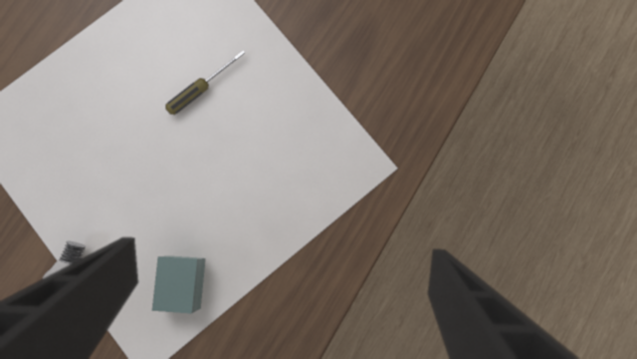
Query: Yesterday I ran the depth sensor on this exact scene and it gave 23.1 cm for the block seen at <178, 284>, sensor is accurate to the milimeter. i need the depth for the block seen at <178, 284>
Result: 23.1 cm.
